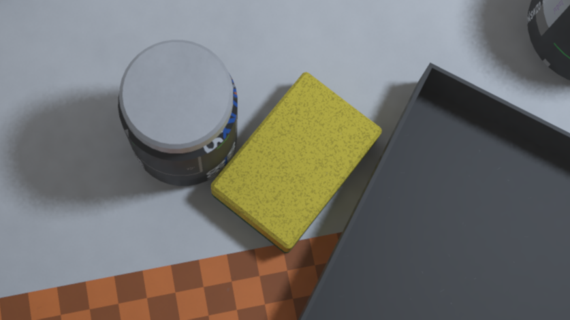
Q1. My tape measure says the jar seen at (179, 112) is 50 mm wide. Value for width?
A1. 50 mm wide.

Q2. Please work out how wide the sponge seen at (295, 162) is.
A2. 47 mm

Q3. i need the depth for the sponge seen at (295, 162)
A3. It's 464 mm away.

